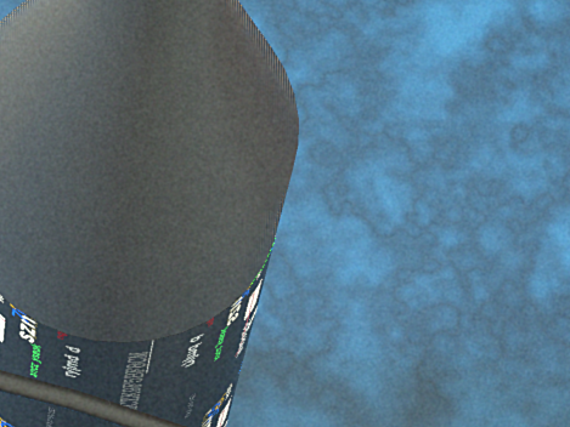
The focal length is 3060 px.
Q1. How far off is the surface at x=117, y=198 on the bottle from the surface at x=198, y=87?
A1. about 3.2 centimeters

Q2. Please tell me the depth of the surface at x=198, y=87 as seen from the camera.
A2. about 63.7 centimeters

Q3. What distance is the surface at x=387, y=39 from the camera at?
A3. about 92 centimeters

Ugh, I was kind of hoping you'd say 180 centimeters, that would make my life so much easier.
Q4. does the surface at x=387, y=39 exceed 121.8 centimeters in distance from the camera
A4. nope

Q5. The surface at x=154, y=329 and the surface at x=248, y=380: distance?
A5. about 17.2 centimeters

